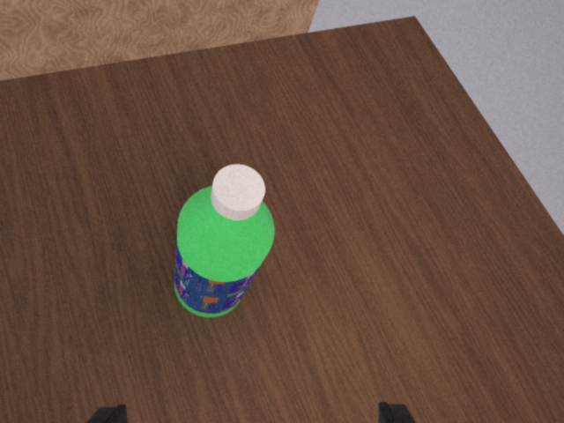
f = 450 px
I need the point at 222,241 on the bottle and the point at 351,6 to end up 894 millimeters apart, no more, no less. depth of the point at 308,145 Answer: The point at 308,145 sits 518 millimeters from the camera.
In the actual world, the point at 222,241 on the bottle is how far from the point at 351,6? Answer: In the real scene, the point at 222,241 on the bottle and the point at 351,6 are separated by 2033 millimeters, point to point.
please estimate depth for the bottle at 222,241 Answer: The range from the camera to the bottle at 222,241 is 277 millimeters.
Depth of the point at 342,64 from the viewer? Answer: The camera sees the point at 342,64 at a depth of 586 millimeters.
